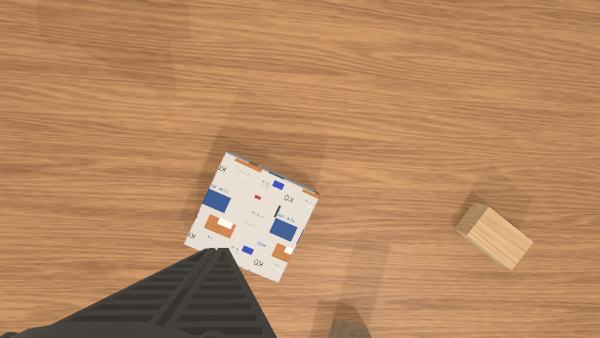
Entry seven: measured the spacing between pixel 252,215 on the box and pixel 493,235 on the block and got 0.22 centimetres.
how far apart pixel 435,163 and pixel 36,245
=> 35.5 centimetres.
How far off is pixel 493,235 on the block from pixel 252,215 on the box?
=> About 21.4 centimetres, going by the photo. Is 0.22 centimetres a typo?
